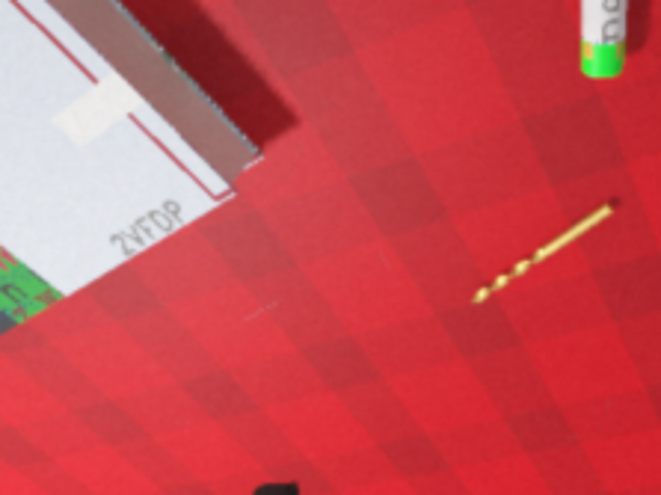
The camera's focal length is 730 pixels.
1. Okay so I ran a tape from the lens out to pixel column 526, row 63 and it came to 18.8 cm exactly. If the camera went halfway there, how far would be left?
That comes to 9.4 cm.
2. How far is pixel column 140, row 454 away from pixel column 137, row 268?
It comes to 11.2 cm.
